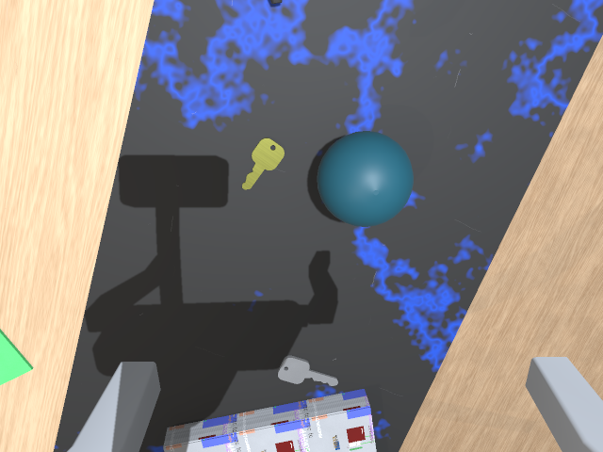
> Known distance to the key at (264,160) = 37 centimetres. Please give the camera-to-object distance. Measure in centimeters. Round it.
37
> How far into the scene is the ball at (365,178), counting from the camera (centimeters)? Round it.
32
